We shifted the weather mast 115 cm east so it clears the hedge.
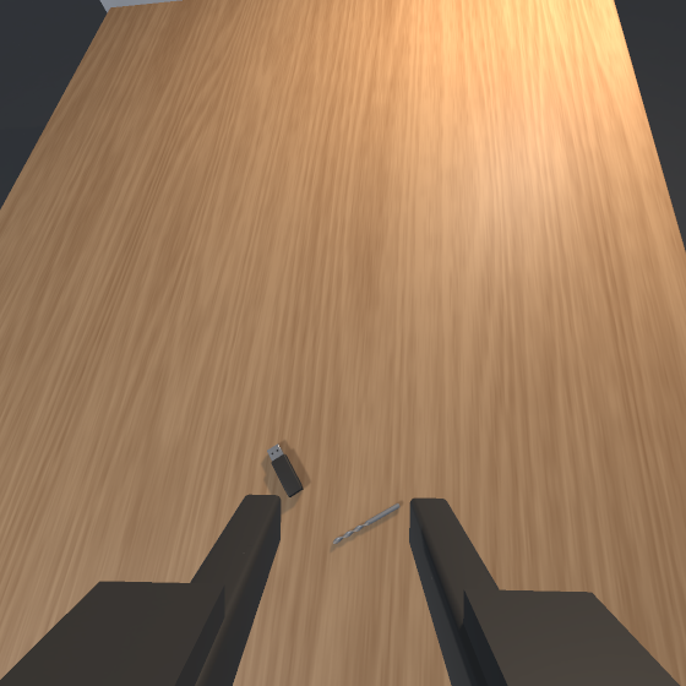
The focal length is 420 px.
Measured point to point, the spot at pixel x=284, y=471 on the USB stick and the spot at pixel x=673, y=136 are 200 cm apart.
